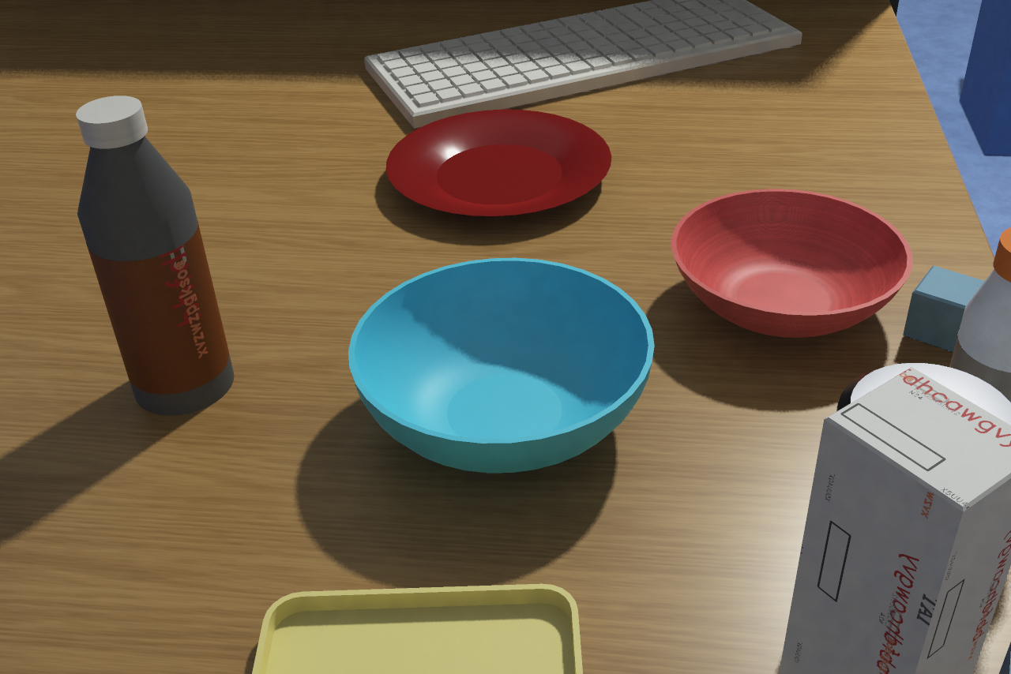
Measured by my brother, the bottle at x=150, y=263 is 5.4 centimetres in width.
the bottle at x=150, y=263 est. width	5.4 centimetres
